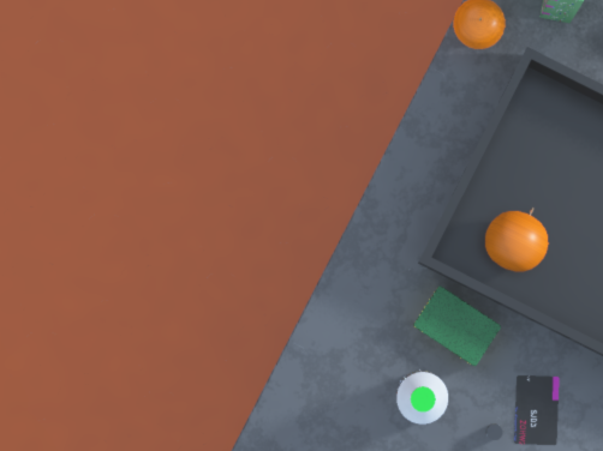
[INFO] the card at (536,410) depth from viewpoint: 2.49 metres
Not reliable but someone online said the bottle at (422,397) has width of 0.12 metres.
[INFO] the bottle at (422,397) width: 0.06 metres
